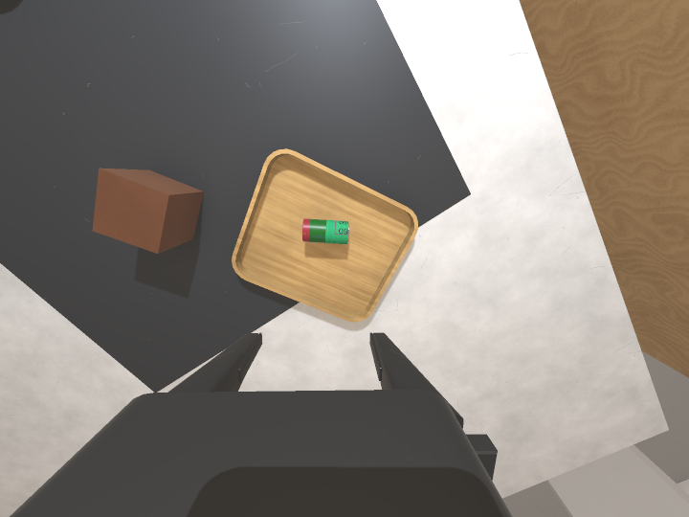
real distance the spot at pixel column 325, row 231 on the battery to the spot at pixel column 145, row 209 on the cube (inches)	6.6
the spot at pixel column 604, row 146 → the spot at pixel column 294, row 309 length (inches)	19.3
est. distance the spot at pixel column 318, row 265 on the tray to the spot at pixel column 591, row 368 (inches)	17.1
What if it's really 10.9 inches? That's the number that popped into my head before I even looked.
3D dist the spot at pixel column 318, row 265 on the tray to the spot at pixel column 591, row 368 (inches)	17.1
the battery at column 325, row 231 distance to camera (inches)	10.4
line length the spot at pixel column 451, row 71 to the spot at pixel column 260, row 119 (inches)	7.8
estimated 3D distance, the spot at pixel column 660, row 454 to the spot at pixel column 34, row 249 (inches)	101
